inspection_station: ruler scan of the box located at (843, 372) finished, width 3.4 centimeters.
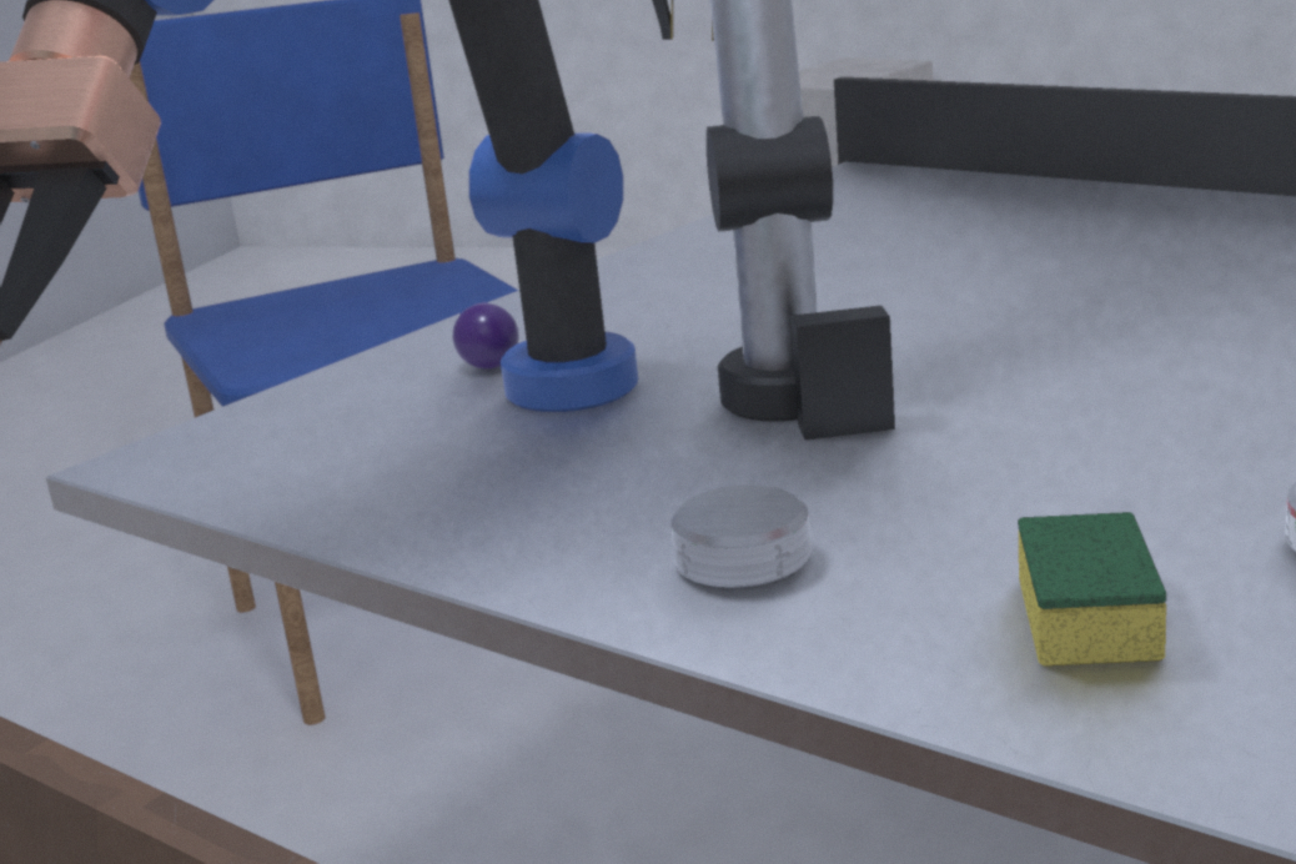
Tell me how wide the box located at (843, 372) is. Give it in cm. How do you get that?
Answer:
Actual span = 3.4 cm (from the question)
There's nothing to calculate: the width is 3.4 cm.
